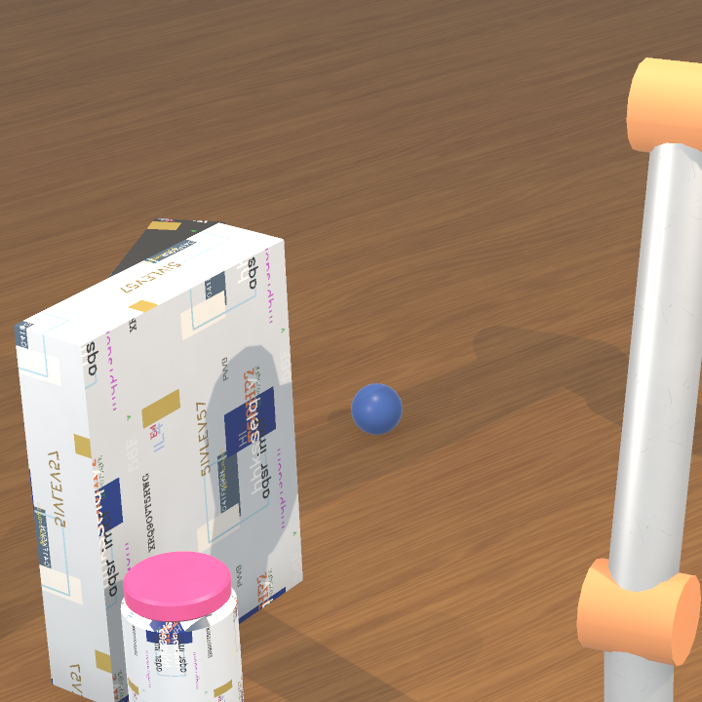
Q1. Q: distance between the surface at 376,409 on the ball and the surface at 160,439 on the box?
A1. 0.4 m

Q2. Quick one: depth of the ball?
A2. 2.06 m

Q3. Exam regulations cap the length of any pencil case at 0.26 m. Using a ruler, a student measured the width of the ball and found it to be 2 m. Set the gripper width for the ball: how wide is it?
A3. I think there's been a mix-up: it looks like 0.04 m, not 2 m.

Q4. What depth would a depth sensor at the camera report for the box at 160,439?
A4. 1.69 m

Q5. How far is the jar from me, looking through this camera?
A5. 1.62 m

